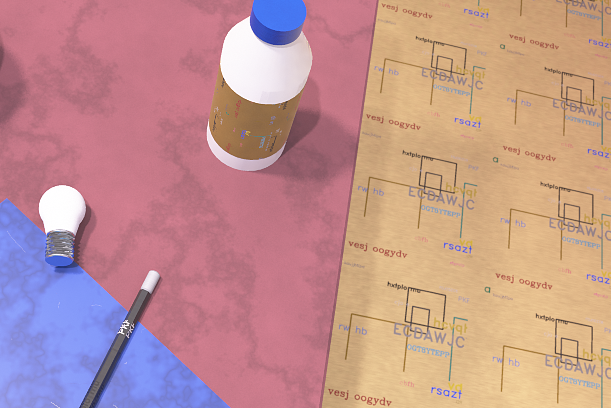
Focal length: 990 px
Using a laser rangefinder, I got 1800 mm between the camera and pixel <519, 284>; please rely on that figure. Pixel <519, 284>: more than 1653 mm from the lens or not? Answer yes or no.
Yes.
